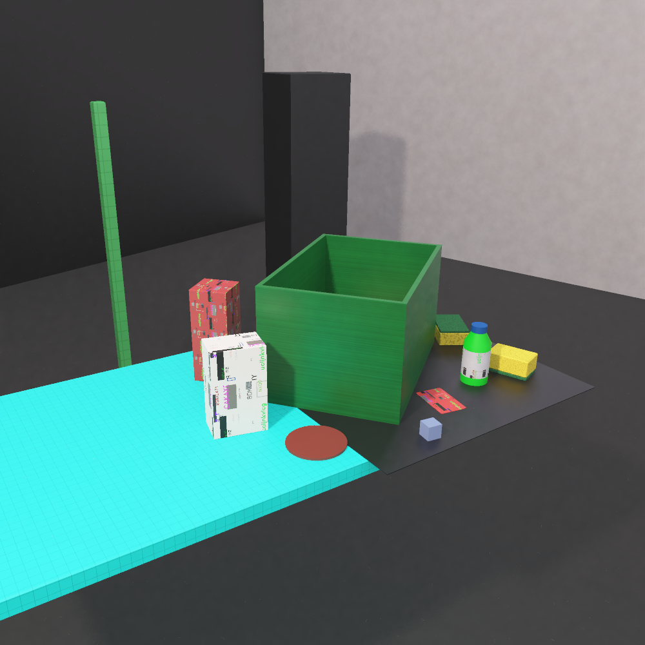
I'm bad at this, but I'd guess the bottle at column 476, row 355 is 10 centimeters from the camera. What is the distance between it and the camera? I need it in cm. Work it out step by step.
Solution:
Physical size ≈ 12.4 cm
Endpoints: (473, 385), (480, 322)
Size in the image = √((480 - 473)² + (385 - 322)²) = 63 px
Focal length ≈ 680 px
Distance from the camera = focal length · physical size / size in the image = 680 · 12.4 / 63 = 133.8 cm
